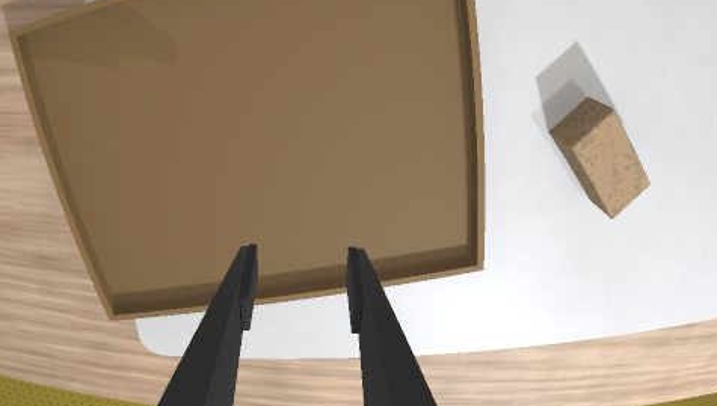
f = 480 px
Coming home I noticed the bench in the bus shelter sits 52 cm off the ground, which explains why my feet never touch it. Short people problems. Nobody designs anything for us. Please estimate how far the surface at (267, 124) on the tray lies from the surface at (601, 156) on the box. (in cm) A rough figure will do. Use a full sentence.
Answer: A straight line from the surface at (267, 124) on the tray to the surface at (601, 156) on the box would be 18 cm long.
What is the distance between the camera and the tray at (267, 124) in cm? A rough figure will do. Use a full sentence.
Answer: The tray at (267, 124) is at a depth of 25 cm.
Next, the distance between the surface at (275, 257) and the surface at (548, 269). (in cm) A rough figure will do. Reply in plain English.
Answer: Straight-line distance, the surface at (275, 257) to the surface at (548, 269): 18 cm.
